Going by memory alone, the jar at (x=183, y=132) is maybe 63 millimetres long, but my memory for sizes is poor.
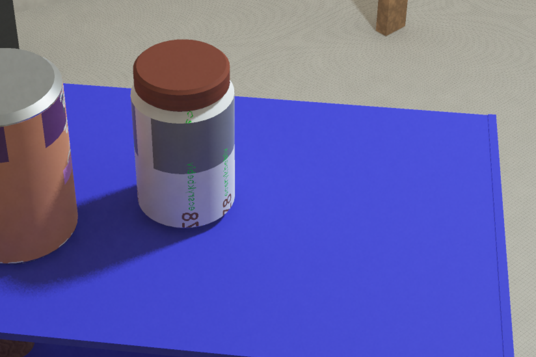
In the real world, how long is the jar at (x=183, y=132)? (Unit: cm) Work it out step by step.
Distance ~ 70.2 cm
Edges: (181, 39), (184, 227)
Size in the image = sqrt((184 - 181)**2 + (227 - 39)**2) = 188 px
Focal length ~ 1170 px
Real size = distance * size in the image / focal length = 70.2 * 188 / 1170 = 11.3 cm
